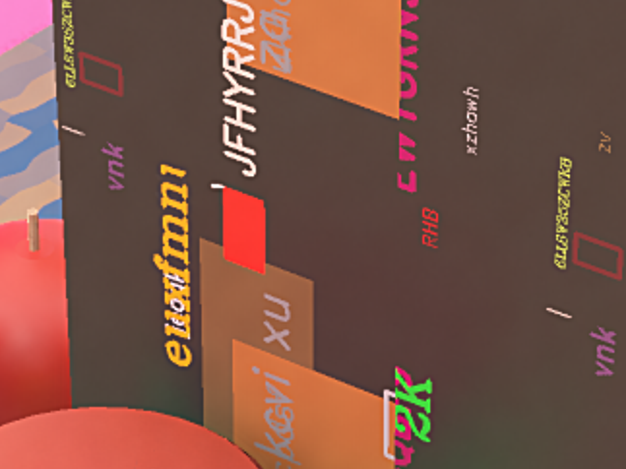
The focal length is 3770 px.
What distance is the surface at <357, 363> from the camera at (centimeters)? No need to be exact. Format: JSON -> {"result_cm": 69}
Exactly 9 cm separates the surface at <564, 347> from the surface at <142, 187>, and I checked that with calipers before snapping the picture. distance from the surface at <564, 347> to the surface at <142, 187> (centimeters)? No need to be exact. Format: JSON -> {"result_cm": 9}
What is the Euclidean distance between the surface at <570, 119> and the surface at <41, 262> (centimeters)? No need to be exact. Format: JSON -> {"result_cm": 25}
